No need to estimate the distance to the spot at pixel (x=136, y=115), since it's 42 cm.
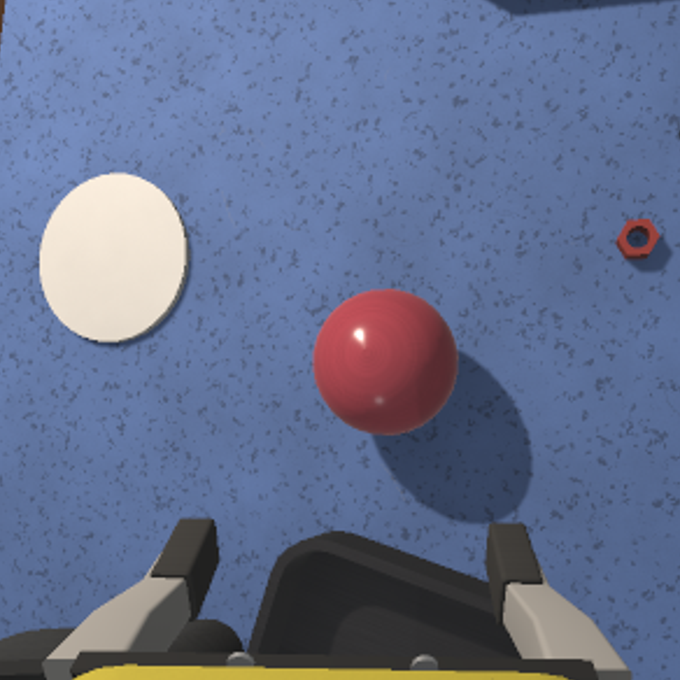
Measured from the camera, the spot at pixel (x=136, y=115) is 42 cm away.
